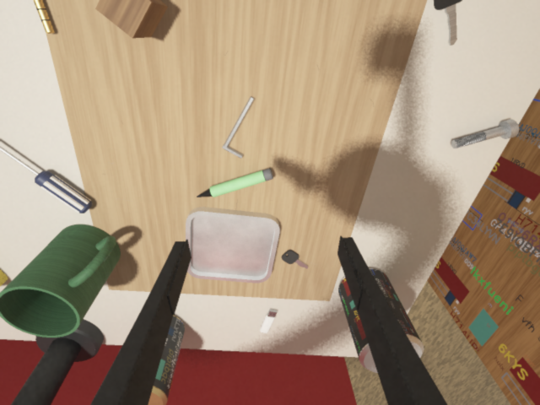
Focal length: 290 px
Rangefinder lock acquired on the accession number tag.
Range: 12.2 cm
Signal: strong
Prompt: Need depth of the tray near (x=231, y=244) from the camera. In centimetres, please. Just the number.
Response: 36.9

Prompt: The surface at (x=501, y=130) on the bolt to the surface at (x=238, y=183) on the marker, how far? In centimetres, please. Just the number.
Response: 27.8

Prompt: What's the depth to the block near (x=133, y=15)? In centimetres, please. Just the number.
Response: 20.7

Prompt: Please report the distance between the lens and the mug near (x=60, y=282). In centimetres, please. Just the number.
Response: 28

